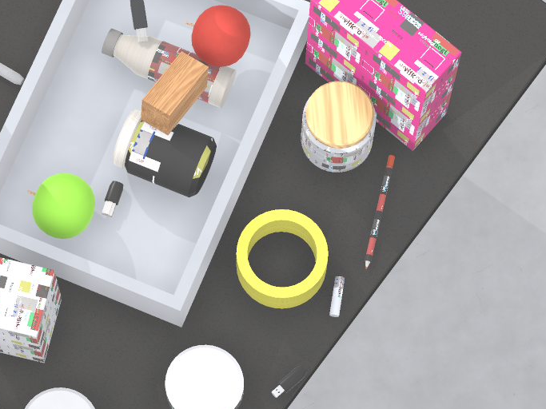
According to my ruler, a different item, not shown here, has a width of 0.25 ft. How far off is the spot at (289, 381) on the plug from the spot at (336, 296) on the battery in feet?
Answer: 0.4 ft.
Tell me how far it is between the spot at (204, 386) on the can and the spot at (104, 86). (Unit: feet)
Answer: 1.2 ft.
